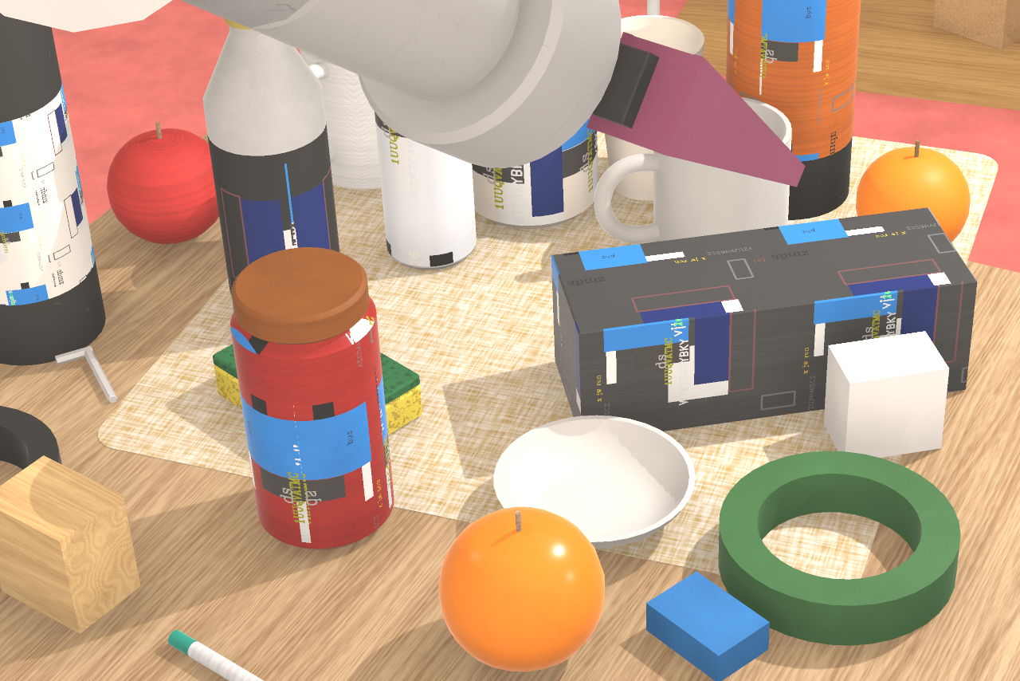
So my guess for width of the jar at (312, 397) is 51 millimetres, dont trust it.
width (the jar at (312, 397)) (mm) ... 66
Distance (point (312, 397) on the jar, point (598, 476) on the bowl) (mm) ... 167
